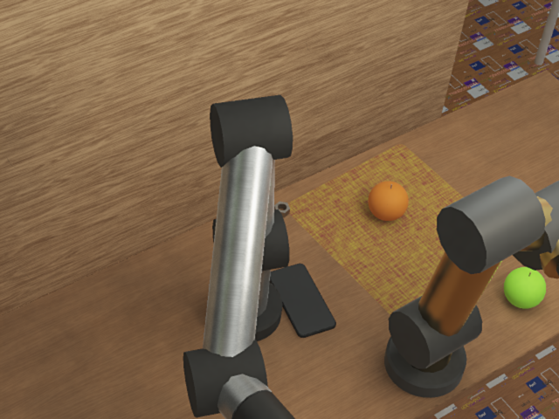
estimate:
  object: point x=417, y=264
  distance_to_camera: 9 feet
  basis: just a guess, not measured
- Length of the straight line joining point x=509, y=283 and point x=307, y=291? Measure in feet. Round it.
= 1
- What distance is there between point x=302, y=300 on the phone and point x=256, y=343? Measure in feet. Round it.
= 1
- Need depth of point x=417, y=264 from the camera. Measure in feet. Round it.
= 7
